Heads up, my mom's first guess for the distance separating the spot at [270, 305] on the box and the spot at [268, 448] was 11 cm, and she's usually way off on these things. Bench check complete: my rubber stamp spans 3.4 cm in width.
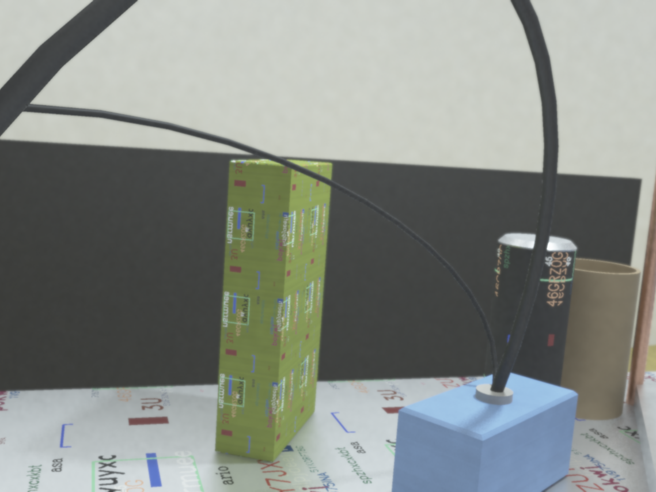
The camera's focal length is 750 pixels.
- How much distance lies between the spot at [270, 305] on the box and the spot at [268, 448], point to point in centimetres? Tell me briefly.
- Looks like 8.7 cm.
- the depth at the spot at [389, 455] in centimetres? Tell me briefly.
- It's about 46.8 cm away.
